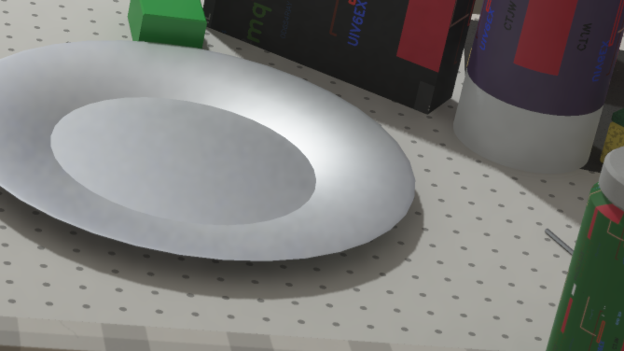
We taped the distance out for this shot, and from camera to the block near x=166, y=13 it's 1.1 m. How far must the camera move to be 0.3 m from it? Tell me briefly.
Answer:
Going by the figure you gave, it's 0.8 m.
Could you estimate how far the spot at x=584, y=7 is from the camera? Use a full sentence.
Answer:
The distance between the lens and the spot at x=584, y=7 is 1.037 m.
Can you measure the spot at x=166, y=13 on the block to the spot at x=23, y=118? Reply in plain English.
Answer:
Straight-line distance, the spot at x=166, y=13 on the block to the spot at x=23, y=118: 0.122 m.
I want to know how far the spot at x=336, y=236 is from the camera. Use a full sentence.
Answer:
The distance between the lens and the spot at x=336, y=236 is 0.958 m.
